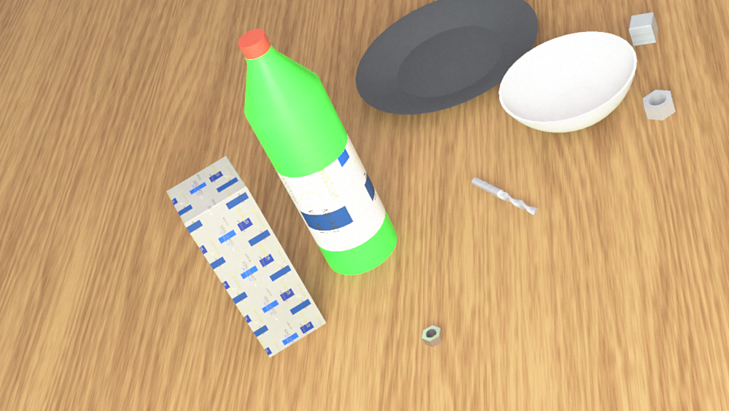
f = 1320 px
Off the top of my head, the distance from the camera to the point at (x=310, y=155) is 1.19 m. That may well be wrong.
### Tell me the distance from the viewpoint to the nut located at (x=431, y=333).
1.39 m.

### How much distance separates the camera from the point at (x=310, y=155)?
1.4 m.

